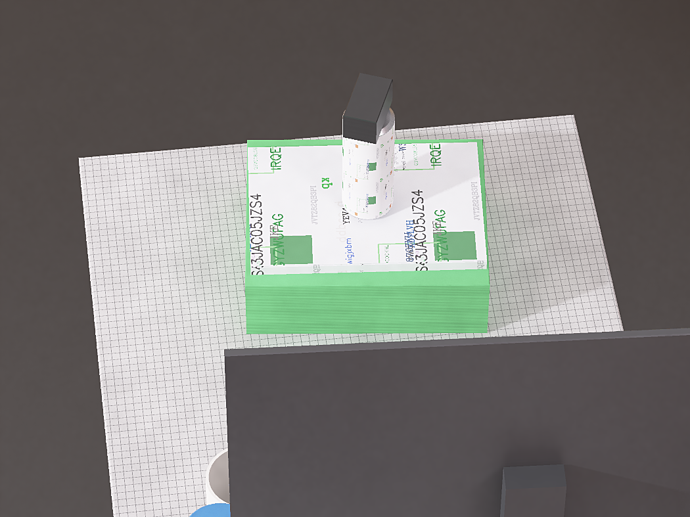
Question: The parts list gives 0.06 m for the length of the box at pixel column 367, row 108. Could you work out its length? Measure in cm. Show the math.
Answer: True span = 6.0 cm (from the question)
No estimate is needed, so the answer is 6.0 cm.
